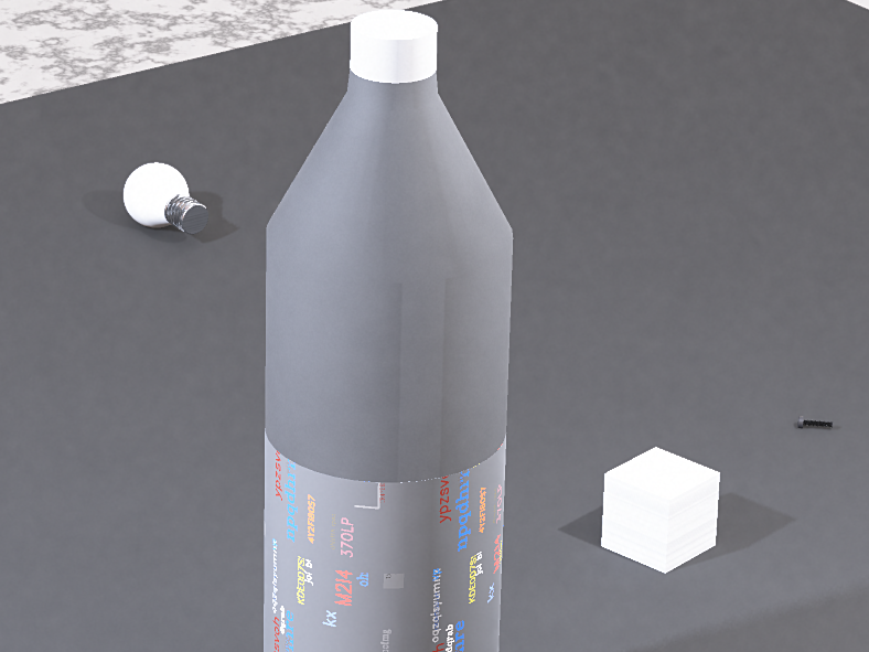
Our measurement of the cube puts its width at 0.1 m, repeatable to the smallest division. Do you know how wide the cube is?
0.1 m

